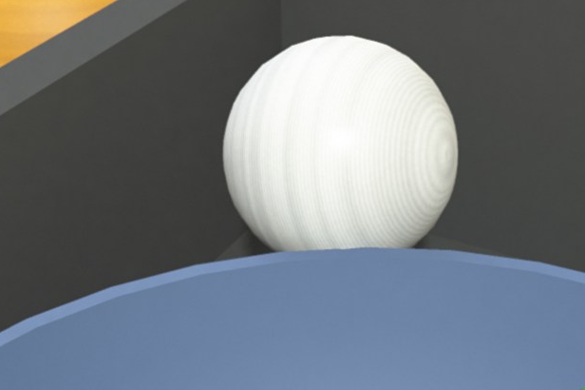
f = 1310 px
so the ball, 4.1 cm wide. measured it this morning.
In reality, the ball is 4.1 cm wide.
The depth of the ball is 21.7 cm.
